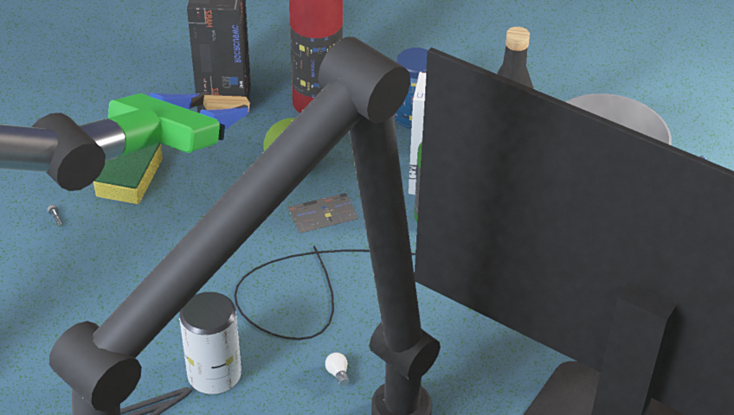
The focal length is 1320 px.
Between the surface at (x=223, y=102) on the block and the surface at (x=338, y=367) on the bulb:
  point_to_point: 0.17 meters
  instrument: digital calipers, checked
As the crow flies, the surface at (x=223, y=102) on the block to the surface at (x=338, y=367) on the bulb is 0.17 meters.
